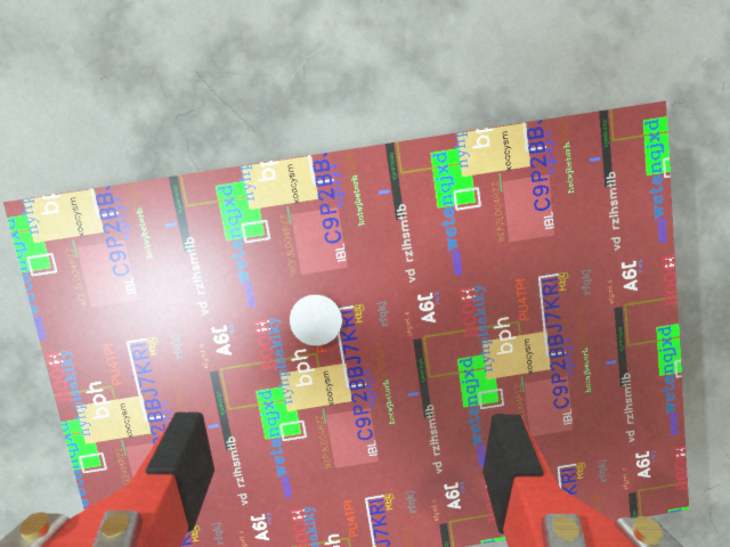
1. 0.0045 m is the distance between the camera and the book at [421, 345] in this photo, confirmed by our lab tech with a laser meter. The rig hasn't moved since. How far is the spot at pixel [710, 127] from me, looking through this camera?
approx. 0.19 m
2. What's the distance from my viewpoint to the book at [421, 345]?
About 0.18 m, going by the photo. Is 0.0045 m a typo?
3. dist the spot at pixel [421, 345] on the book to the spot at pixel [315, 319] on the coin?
approx. 0.04 m
